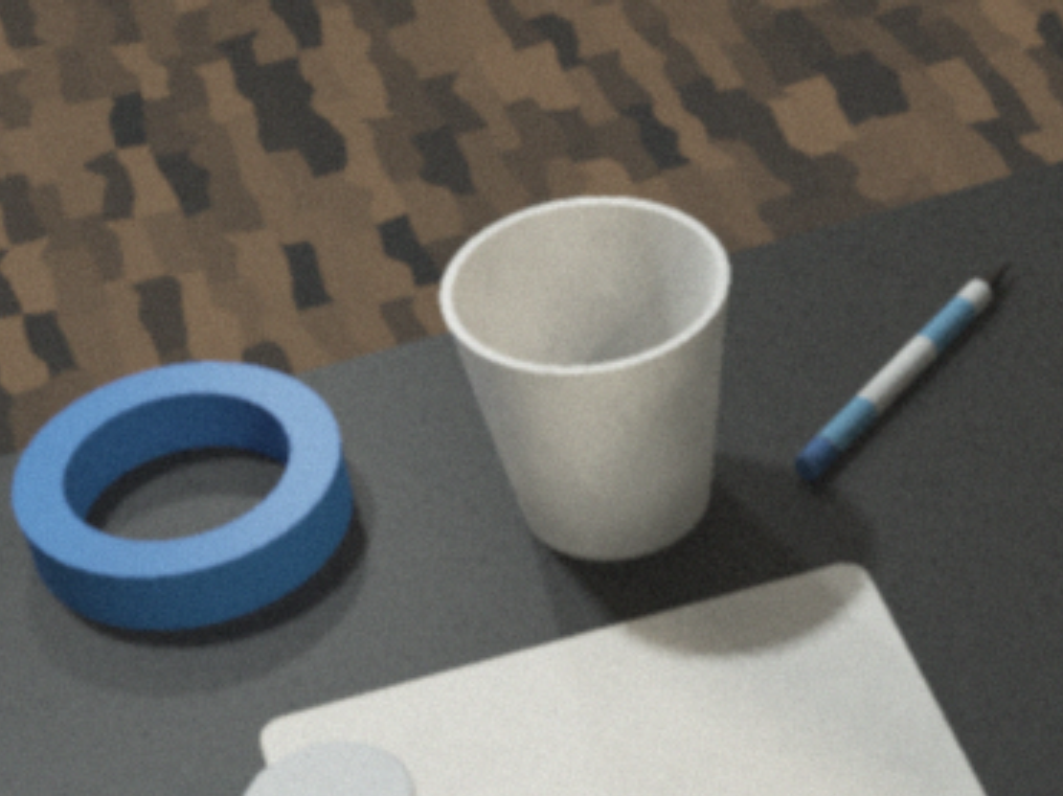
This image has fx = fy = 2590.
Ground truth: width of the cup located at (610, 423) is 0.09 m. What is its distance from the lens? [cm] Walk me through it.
Real span = 9.0 cm (as stated)
Opposite edges: (487, 421), (722, 327)
Apparent span = √((722 - 487)² + (421 - 327)²) = 253 px
Depth = focal length × real span / apparent span = 2590 × 9.0 / 253 = 92.1 cm
